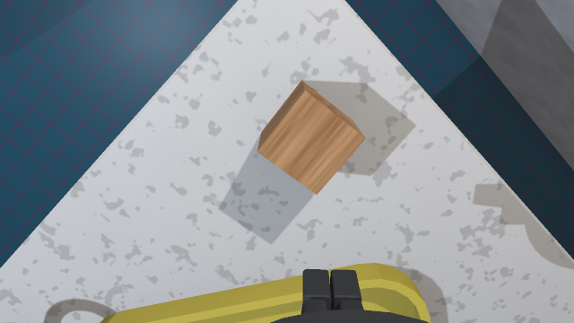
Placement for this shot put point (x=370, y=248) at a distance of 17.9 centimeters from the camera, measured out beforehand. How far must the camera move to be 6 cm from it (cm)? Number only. 11.9
